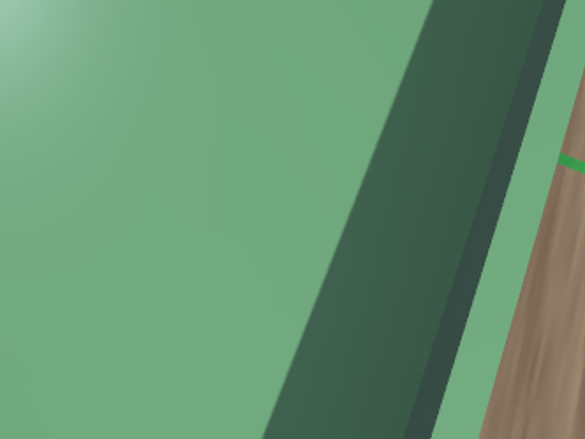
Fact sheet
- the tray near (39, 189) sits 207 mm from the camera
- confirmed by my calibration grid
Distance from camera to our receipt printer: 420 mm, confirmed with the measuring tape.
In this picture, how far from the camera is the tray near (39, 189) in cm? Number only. 20.7
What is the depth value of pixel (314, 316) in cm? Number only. 20.9
